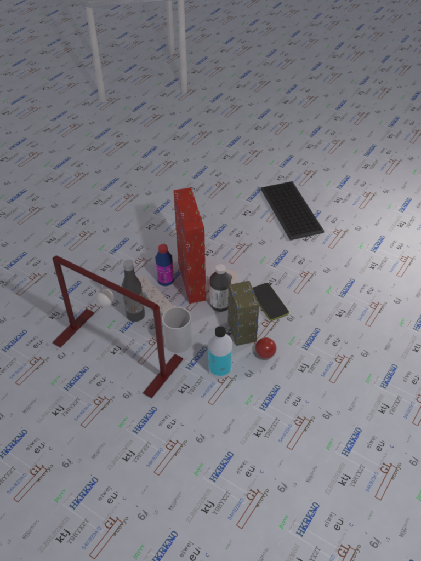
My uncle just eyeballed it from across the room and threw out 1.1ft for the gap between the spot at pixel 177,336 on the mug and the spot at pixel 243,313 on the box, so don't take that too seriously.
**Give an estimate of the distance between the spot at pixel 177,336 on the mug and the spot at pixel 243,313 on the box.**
About 0.7ft.

